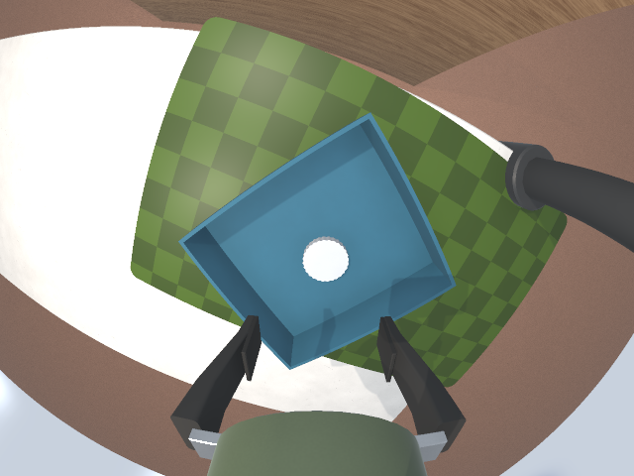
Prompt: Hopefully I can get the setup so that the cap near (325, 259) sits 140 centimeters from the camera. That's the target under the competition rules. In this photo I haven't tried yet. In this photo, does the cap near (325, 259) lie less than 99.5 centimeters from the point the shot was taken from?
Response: yes

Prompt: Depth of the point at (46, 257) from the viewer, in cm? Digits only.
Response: 34.6

